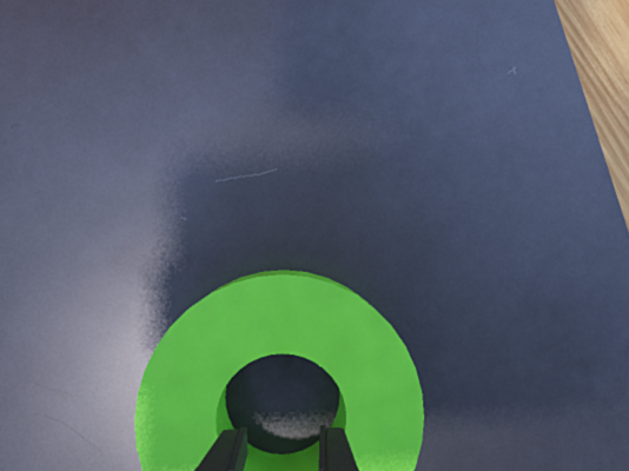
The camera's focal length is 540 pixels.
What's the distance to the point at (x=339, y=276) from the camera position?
approximately 154 mm
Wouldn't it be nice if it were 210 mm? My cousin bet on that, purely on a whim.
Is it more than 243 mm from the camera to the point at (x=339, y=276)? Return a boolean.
false
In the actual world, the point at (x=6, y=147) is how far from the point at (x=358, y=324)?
approximately 107 mm
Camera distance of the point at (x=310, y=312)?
approximately 135 mm
